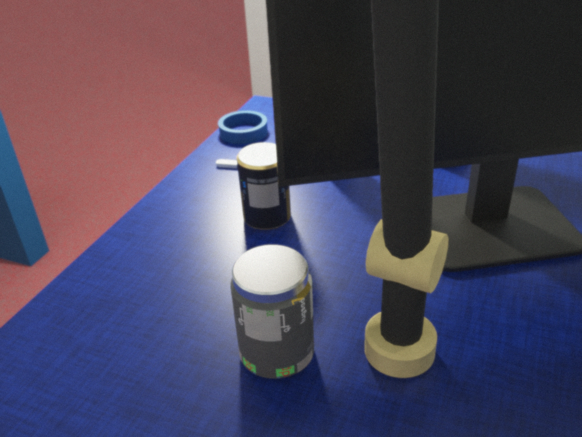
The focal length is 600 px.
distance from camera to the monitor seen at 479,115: 76.1 cm
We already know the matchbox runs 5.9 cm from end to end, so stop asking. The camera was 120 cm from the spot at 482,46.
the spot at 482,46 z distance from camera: 120 cm
